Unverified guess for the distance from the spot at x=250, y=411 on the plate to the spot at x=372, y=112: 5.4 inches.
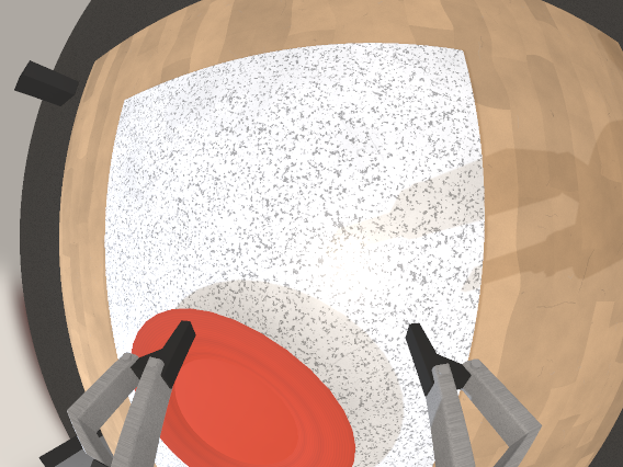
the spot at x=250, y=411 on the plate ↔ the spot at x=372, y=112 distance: 8.2 inches.
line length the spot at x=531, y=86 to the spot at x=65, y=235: 18.6 inches.
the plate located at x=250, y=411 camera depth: 5.7 inches.
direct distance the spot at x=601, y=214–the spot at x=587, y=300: 2.5 inches.
